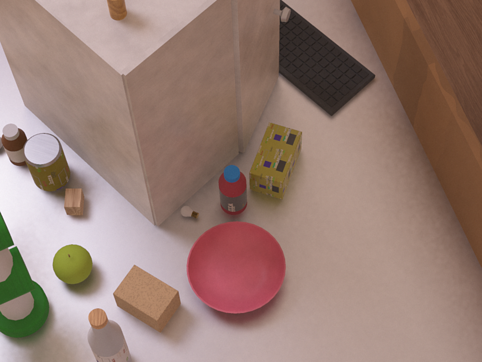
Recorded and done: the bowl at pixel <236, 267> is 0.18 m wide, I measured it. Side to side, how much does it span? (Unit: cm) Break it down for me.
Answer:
Physical span = 18.0 cm (as stated)
No estimate is needed, so the answer is 18.0 cm.
